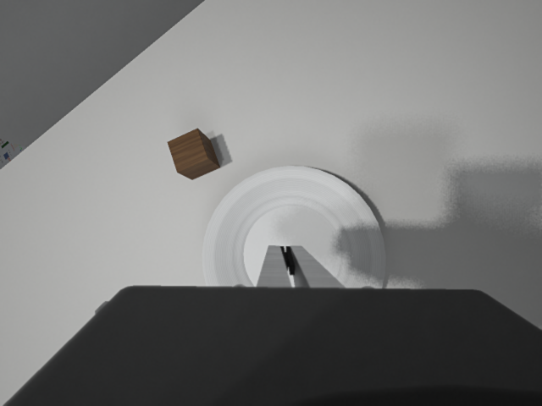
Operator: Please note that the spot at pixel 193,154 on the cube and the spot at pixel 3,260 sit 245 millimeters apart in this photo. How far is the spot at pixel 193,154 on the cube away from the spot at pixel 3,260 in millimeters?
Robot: 245 millimeters
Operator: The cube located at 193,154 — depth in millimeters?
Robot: about 243 millimeters
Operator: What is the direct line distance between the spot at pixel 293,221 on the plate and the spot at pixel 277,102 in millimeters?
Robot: about 115 millimeters
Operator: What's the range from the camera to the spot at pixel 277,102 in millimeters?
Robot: about 269 millimeters
